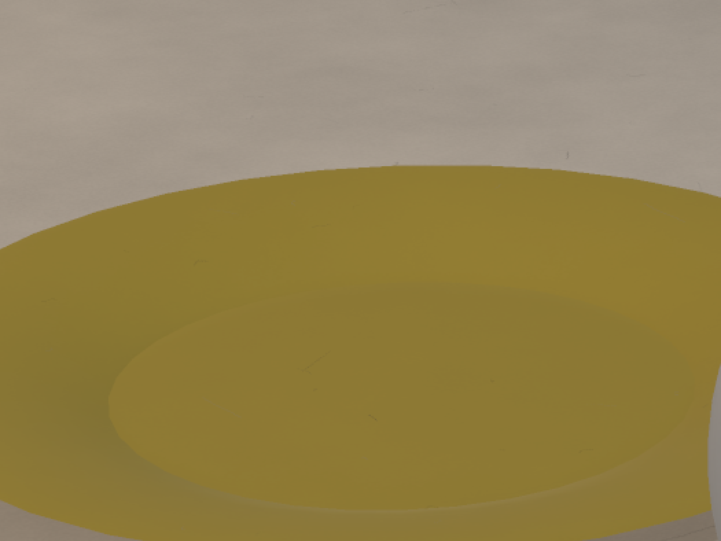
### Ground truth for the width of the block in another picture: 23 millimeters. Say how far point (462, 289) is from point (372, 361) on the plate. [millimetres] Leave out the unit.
41

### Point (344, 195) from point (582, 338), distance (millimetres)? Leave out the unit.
78

